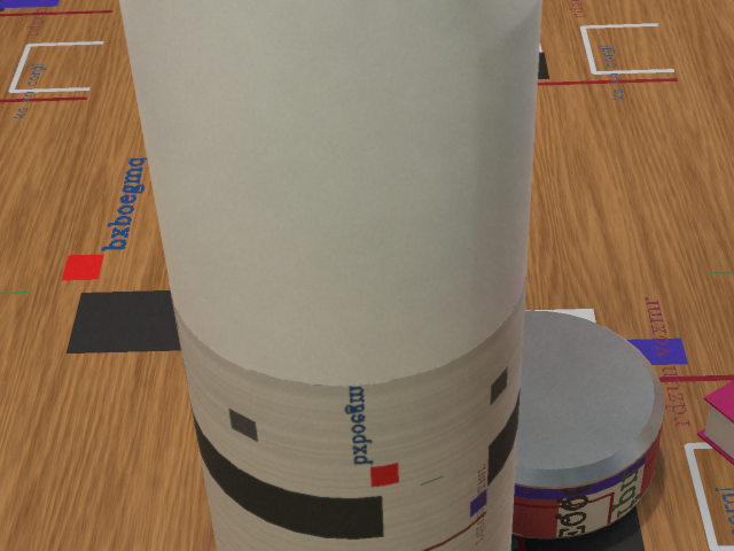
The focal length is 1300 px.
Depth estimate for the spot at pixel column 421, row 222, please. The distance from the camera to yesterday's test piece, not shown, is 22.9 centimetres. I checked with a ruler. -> Maybe 26.2 centimetres.
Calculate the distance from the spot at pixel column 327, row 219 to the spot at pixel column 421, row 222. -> ~1.9 centimetres
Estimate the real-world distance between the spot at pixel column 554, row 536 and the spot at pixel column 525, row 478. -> It comes to 2.9 centimetres.
